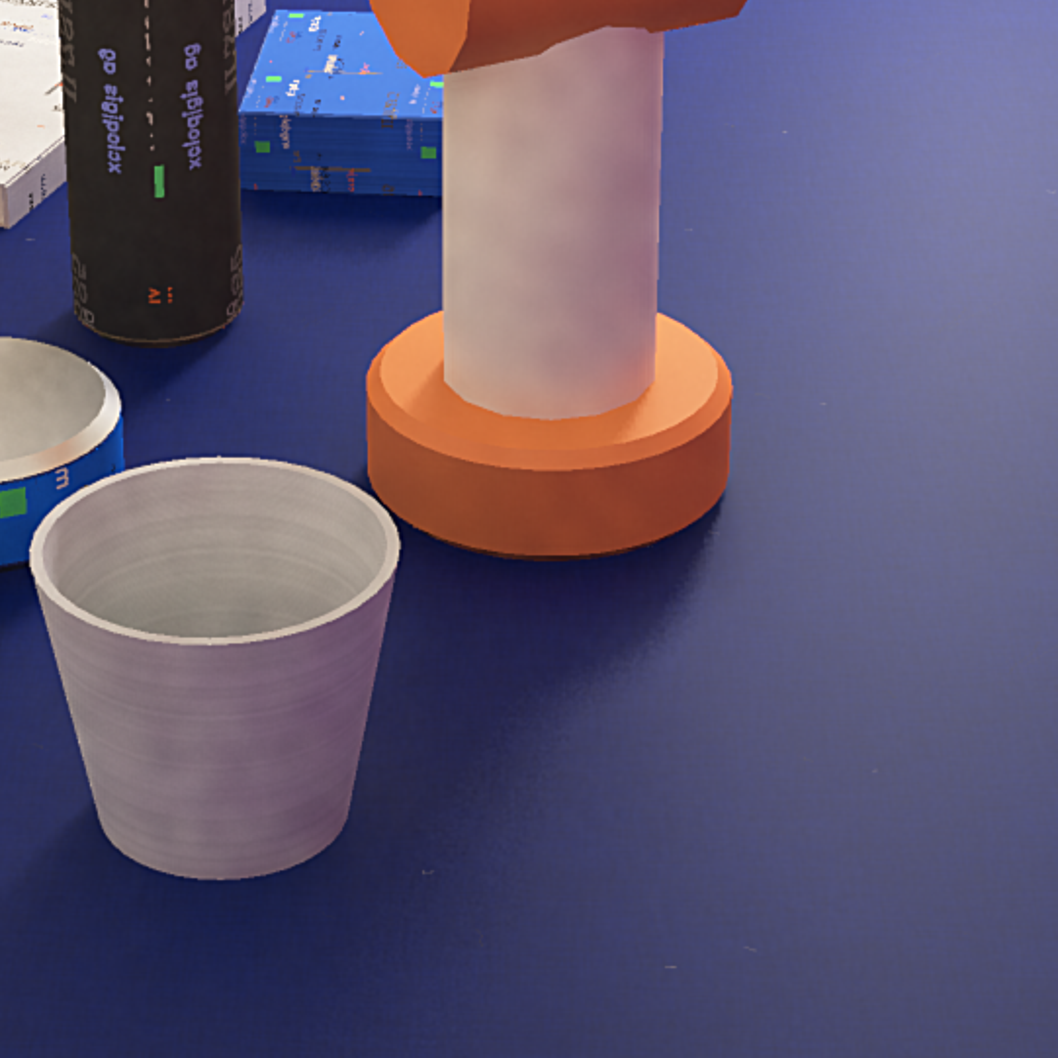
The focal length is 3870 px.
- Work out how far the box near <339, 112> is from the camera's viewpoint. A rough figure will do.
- Depth: 127 centimetres.
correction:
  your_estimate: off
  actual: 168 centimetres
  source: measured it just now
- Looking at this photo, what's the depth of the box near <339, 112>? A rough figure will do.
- No need to estimate: it's 168 centimetres.
